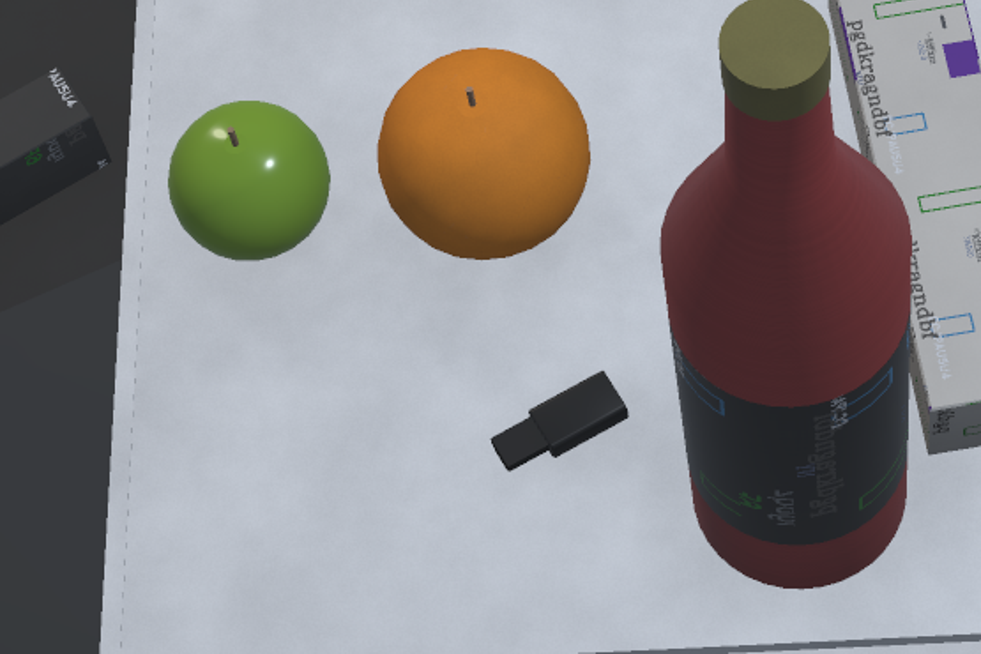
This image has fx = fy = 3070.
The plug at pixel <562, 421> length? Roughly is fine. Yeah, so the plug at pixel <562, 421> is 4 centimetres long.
4 centimetres.
